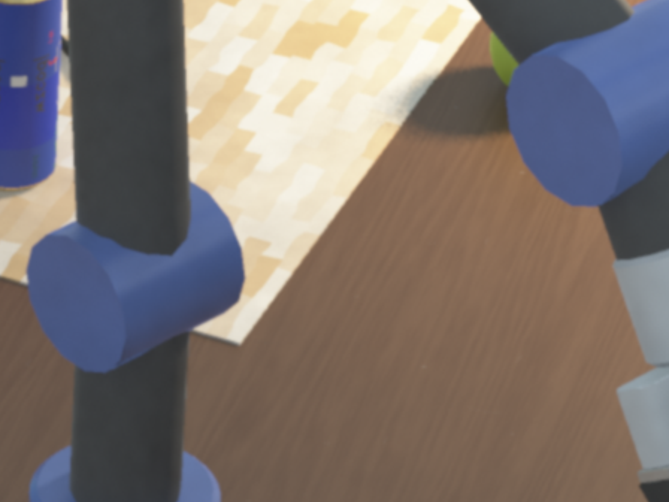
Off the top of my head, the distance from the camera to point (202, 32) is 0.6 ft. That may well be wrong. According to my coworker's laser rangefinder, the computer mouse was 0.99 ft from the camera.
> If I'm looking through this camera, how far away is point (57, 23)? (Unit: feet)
13.8 ft
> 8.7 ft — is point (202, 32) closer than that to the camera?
no
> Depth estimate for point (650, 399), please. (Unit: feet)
11.5 ft
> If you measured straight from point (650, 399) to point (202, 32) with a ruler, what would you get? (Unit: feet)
3 ft
